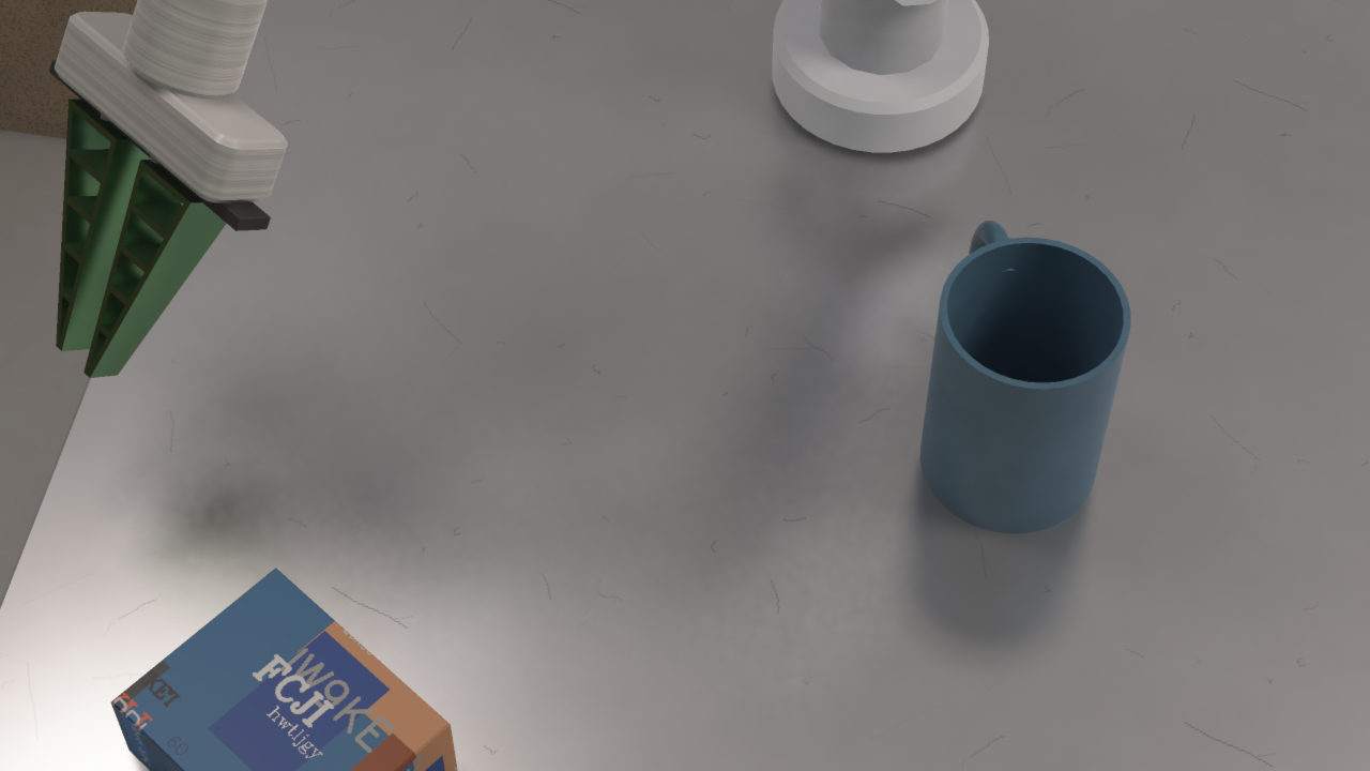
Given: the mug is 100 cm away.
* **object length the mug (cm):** 12.5
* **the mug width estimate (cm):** 7.3
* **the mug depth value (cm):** 100
